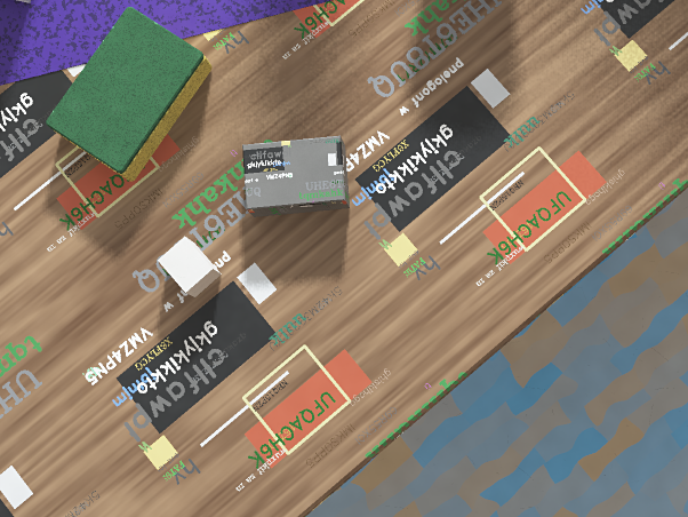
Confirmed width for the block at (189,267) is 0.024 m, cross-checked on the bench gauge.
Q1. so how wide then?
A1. 0.024 m

